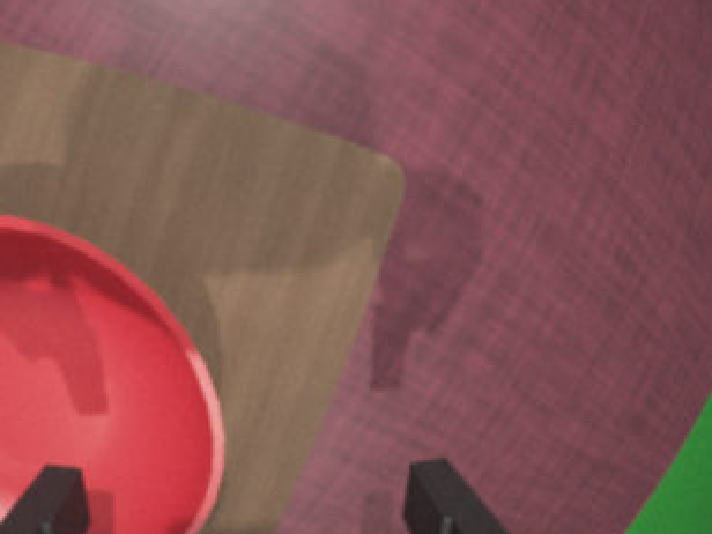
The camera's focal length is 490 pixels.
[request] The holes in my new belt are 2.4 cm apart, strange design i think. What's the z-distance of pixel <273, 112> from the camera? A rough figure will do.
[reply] 16 cm
